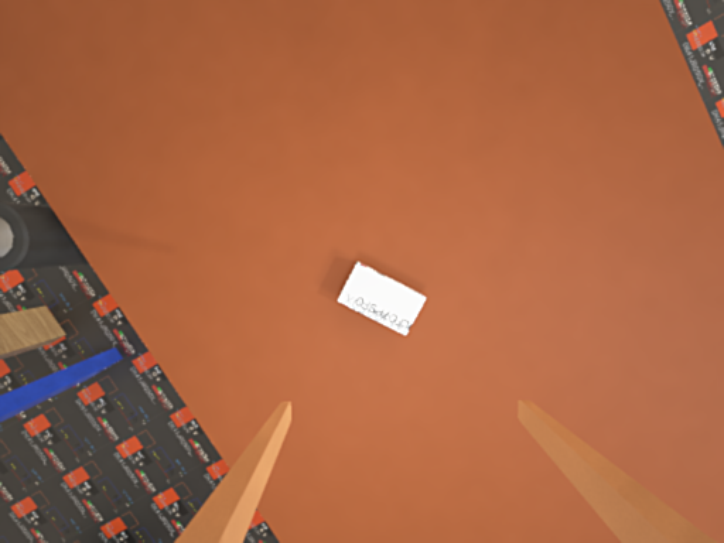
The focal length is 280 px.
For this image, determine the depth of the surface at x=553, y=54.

Roughly 13.7 in from the viewpoint.

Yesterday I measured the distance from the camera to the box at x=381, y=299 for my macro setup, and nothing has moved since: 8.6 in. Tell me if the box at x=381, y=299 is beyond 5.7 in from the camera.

Yep.

